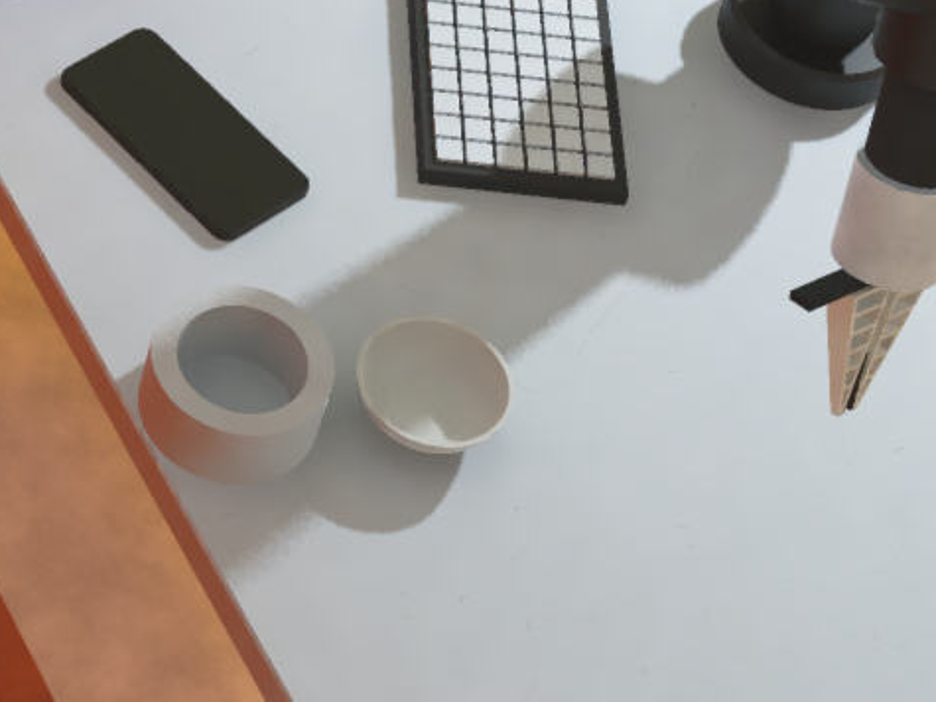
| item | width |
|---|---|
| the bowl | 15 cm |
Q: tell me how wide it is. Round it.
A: 15 cm
